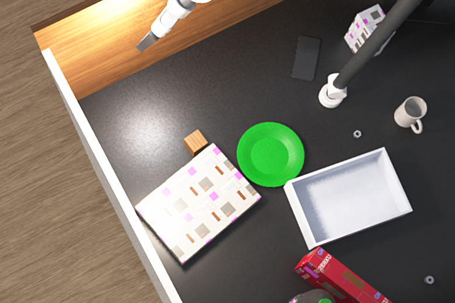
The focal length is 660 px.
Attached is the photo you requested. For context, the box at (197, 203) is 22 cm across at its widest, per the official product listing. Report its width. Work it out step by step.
True span ≈ 22.0 cm, as given
Answer: 22.0 cm
